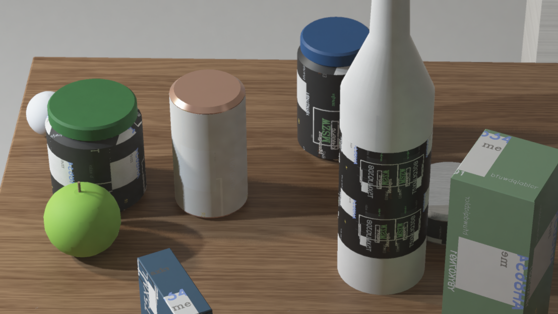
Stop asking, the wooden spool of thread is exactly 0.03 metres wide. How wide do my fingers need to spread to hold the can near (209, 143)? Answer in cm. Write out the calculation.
Depth ≈ 152.6 cm
Opposite edges: (172, 145), (246, 143)
Size in the image = √((246 - 172)² + (145 - 143)²) = 74 px
Focal length ≈ 1740 px
Physical size = depth × size in the image / focal length = 152.6 × 74 / 1740 = 6.5 cm
